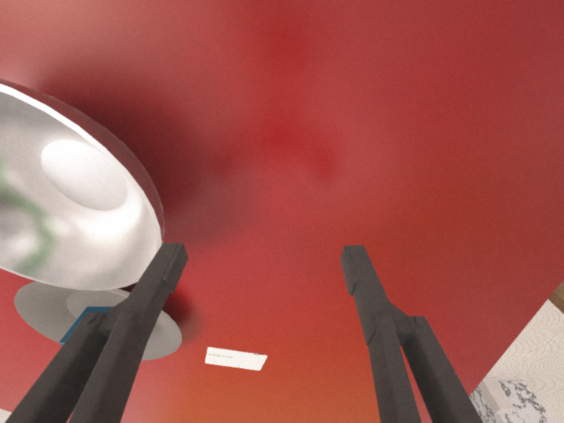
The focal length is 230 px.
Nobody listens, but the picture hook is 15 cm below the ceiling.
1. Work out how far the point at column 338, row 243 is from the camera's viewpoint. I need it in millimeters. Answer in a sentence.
Measured from the camera, the point at column 338, row 243 is 202 millimetres away.
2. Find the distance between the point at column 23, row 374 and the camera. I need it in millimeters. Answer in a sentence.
The range from the camera to the point at column 23, row 374 is 394 millimetres.
